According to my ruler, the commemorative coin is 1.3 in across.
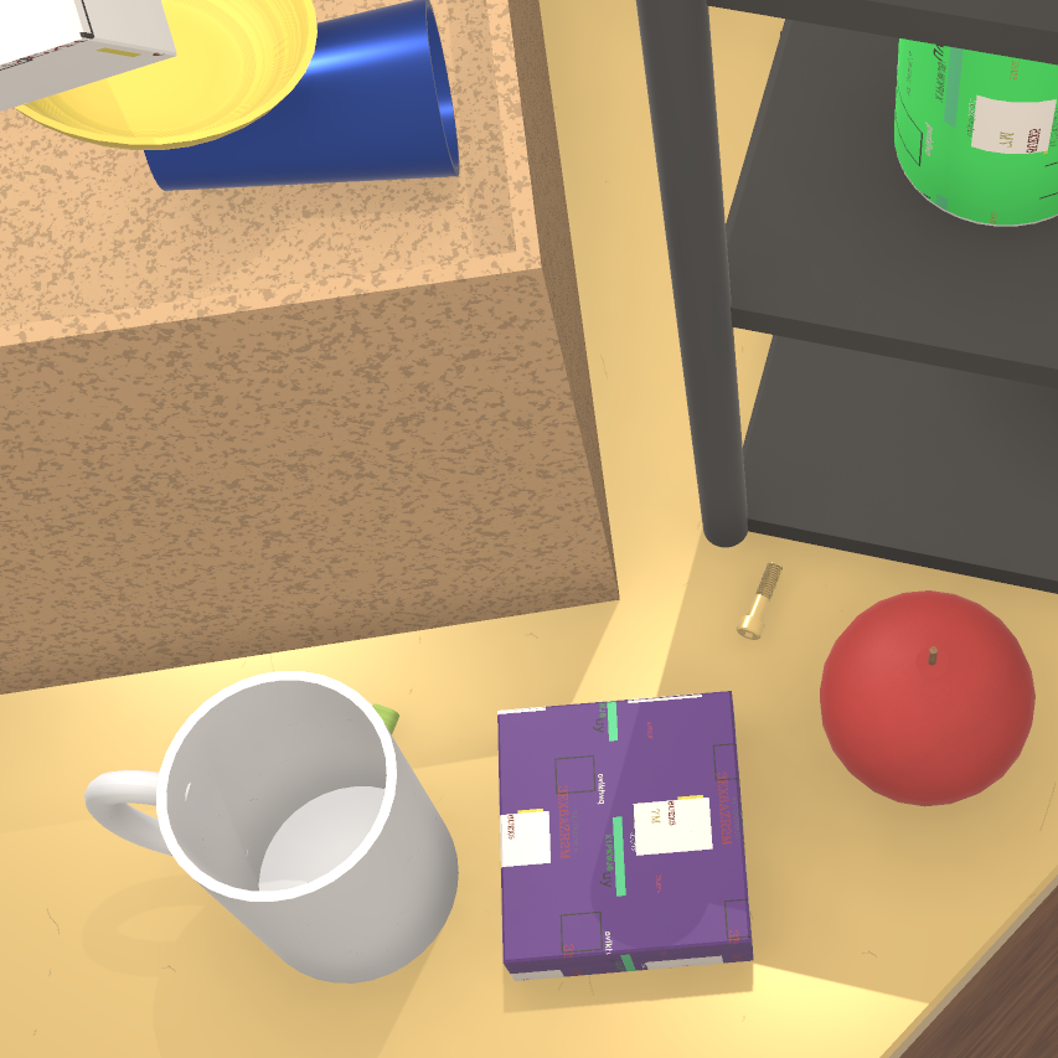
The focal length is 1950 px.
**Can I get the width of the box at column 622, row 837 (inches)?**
3.1

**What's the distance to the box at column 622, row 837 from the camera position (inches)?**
25.2

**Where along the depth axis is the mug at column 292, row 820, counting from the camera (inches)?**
26.4

